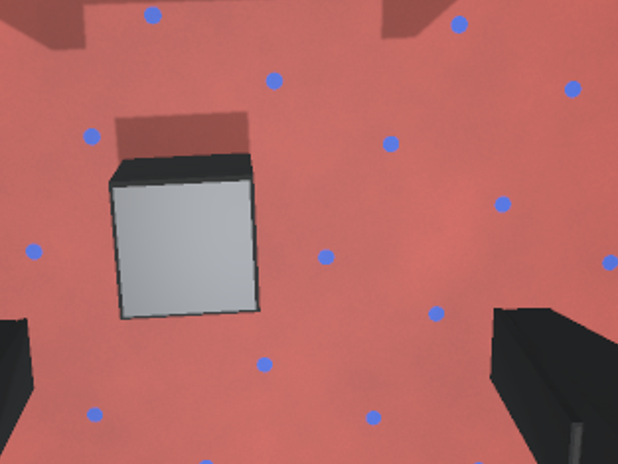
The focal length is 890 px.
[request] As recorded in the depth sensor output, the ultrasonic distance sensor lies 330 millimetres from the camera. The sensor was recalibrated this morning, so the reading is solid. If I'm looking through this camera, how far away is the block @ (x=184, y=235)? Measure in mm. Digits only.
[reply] 208
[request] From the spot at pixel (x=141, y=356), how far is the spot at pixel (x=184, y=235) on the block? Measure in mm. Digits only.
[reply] 57
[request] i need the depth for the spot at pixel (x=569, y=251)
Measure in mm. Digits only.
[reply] 254
